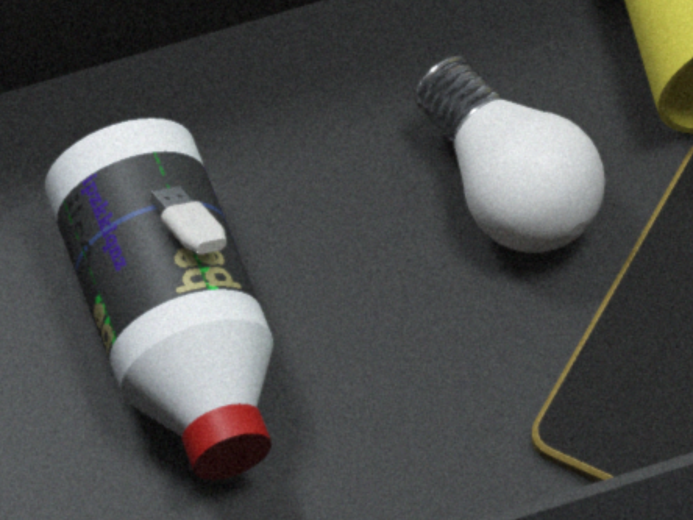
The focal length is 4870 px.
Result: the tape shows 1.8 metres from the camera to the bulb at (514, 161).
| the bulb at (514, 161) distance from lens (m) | 1.8 |
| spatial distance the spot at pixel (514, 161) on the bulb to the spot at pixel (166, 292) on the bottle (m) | 0.14 |
